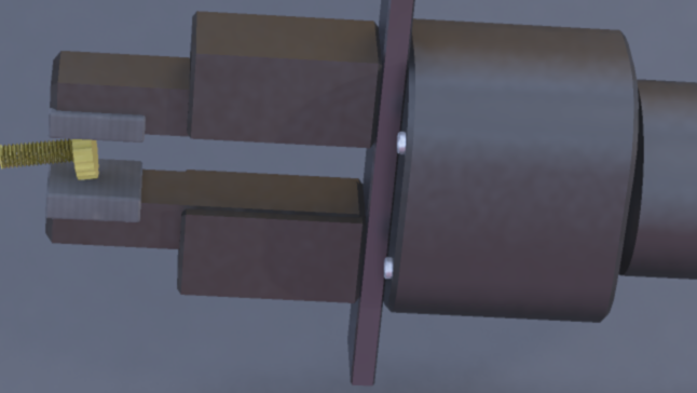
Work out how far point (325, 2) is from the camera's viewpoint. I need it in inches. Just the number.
34.8
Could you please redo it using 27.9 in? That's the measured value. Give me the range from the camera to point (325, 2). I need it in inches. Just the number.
27.9
